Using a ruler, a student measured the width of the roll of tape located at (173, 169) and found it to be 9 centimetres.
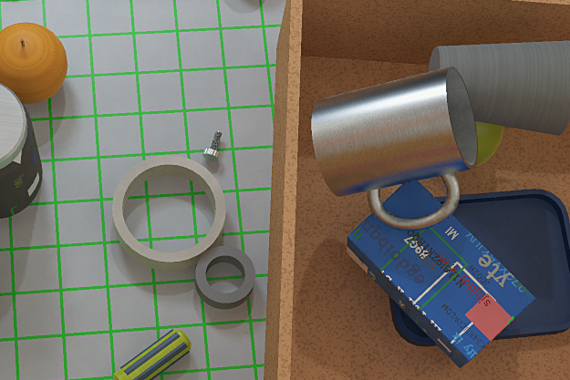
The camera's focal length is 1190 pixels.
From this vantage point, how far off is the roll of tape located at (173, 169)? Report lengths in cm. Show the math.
Real size ≈ 9.0 cm (as stated)
Opposite edges: (112, 212), (224, 212)
Size in pixels = 224 - 112 = 112 px
Distance from the camera = focal length * real size / size in pixels = 1190 * 9.0 / 112 = 95.6 cm
